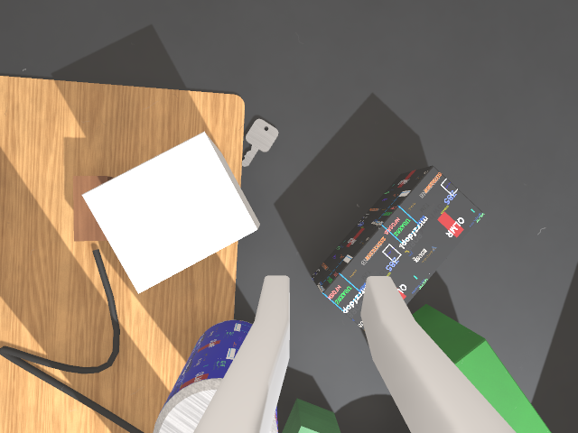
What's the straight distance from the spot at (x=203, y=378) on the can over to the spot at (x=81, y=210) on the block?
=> 165 millimetres
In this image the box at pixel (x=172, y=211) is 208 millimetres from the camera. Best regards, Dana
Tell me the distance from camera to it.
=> 208 millimetres
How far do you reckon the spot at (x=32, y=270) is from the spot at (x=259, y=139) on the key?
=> 232 millimetres
